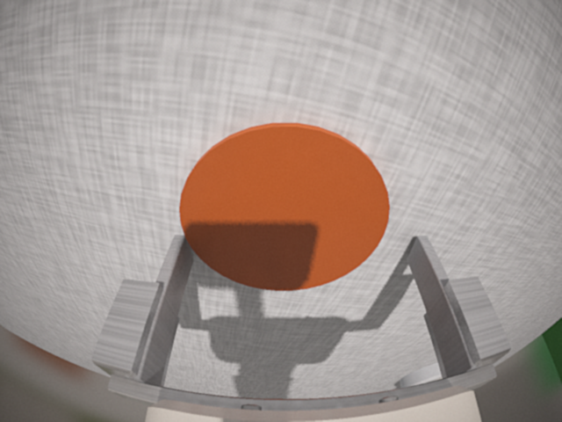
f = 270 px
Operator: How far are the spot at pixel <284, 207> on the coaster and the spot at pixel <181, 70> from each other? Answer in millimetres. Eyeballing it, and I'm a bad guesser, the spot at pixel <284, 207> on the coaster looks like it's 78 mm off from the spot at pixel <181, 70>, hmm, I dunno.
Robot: Approx. 60 mm
